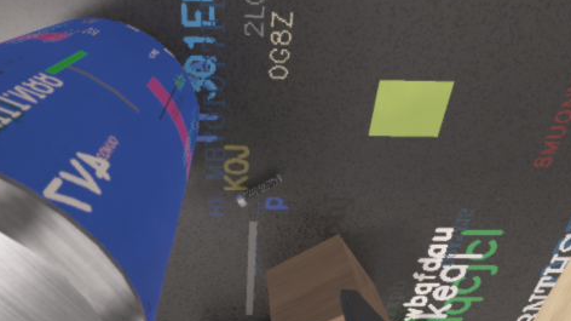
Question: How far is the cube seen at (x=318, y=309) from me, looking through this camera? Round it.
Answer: 16 centimetres.

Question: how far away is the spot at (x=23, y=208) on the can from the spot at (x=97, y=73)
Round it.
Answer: 5 centimetres.

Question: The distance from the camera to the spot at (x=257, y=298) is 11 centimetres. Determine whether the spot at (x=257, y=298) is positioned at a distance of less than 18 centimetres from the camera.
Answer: Yes.

